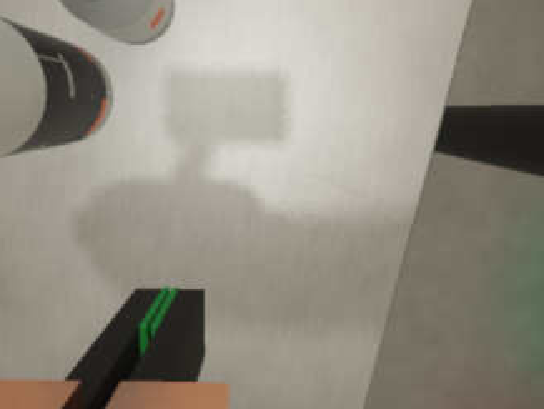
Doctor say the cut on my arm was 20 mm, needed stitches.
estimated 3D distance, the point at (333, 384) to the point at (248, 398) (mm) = 62
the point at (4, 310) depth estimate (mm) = 335
